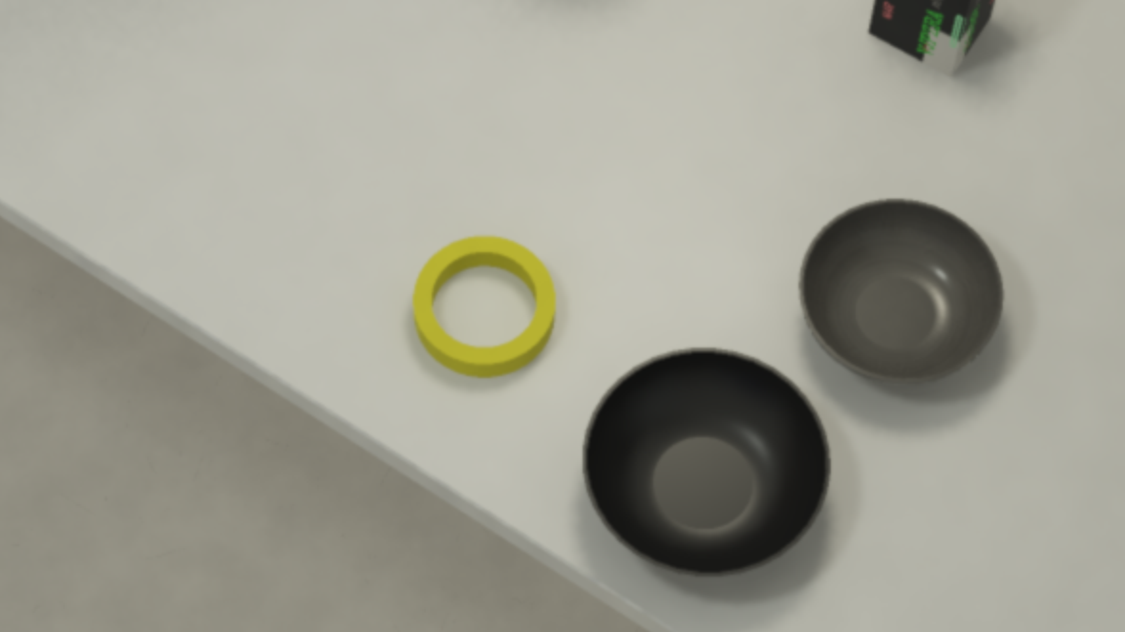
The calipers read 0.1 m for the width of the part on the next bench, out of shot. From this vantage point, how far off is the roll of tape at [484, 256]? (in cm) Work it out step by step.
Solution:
Physical size ≈ 10.1 cm
Opposite edges: (413, 306), (554, 306)
Apparent size = 554 − 413 = 141 px
Focal length ≈ 3160 px
Distance from the camera = focal length × physical size ÷ apparent size = 3160 × 10.1 ÷ 141 = 226.4 cm
